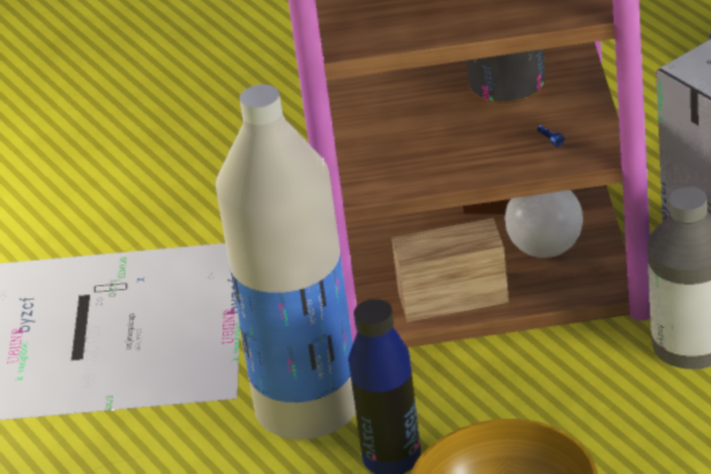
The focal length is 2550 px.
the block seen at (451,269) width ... 0.09 metres.
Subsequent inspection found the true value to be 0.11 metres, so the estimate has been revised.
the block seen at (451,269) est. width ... 0.11 metres.
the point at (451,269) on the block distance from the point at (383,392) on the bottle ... 0.23 metres.
